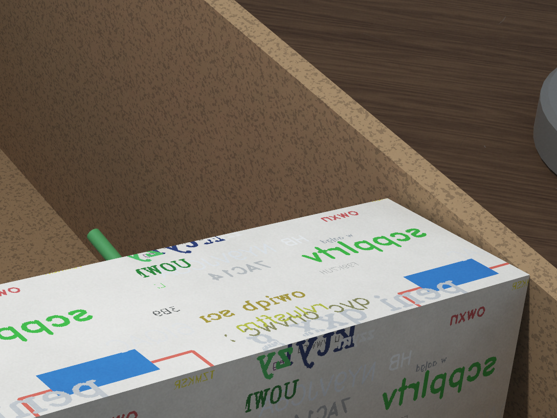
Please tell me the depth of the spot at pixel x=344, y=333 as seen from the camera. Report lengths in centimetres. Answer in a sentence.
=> The distance between the lens and the spot at pixel x=344, y=333 is 40.9 centimetres.
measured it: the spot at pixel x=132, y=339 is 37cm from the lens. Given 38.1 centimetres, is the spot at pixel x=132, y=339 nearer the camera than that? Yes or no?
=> Yes.
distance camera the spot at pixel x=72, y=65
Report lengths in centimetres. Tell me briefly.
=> The depth of the spot at pixel x=72, y=65 is 66.7 centimetres.
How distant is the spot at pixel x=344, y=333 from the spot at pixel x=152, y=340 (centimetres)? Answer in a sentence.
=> The 3D distance between the spot at pixel x=152, y=340 and the spot at pixel x=344, y=333 comes to 5.3 centimetres.
